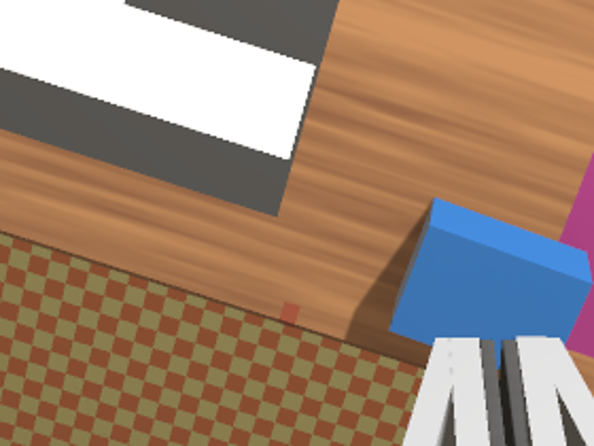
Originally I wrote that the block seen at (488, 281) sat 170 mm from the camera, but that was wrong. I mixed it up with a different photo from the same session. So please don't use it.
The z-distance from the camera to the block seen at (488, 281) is 189 mm.
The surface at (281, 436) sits 1142 mm from the camera.
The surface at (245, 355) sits 1112 mm from the camera.
